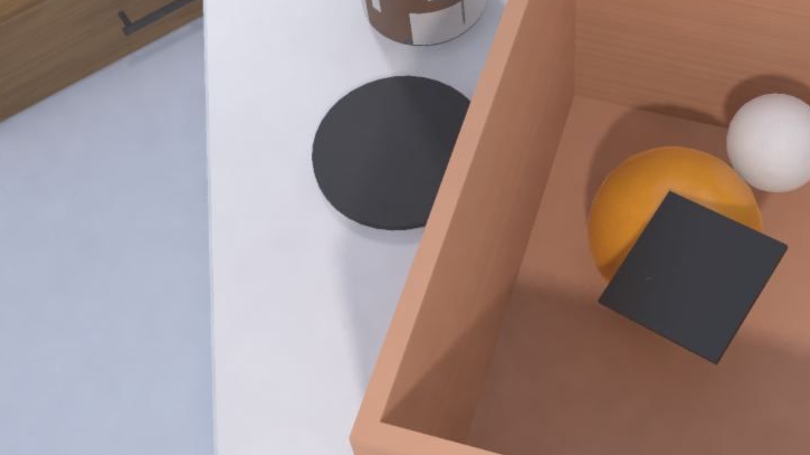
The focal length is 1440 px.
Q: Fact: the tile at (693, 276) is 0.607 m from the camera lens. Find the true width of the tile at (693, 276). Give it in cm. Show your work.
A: Distance ≈ 60.7 cm (as stated)
Endpoints: (637, 240), (750, 308)
Apparent span = √((750 - 637)² + (308 - 240)²) = 132 px
Real span = distance × apparent span / focal length = 60.7 × 132 / 1440 = 5.6 cm
